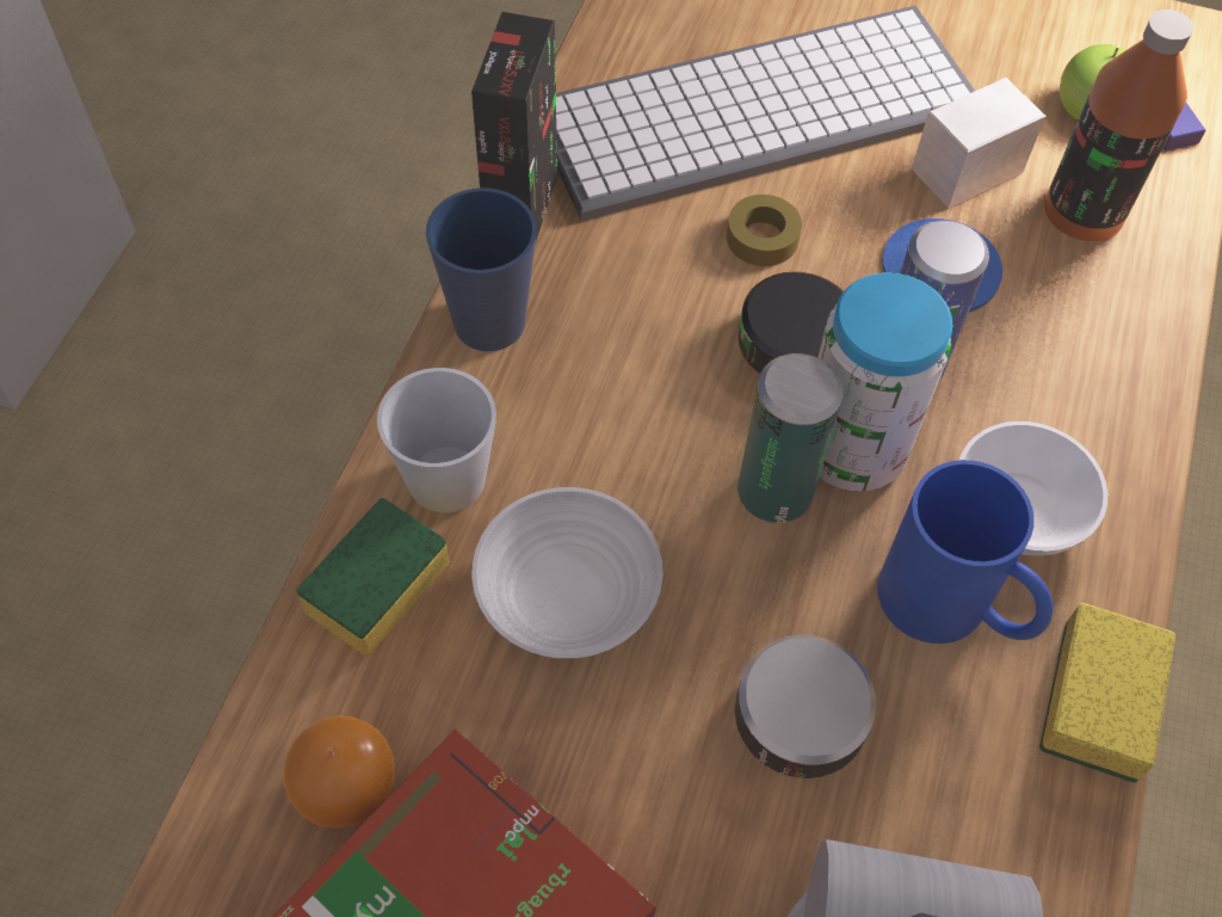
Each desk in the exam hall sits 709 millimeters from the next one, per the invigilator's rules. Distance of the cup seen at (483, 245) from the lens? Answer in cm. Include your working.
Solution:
Real size ≈ 11.5 cm
Endpoints: (468, 190), (515, 340)
Apparent size = √((515 - 468)² + (340 - 190)²) = 157 px
Focal length ≈ 1380 px
Depth = focal length · real size / apparent size = 1380 · 11.5 / 157 = 101.1 cm
